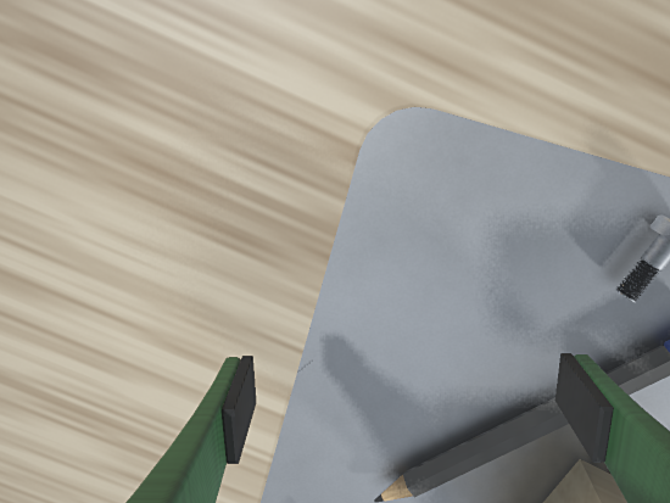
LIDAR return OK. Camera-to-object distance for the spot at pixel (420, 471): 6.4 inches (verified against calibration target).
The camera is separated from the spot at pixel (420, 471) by 6.4 inches.
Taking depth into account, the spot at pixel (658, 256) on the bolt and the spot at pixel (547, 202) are 1.1 inches apart.
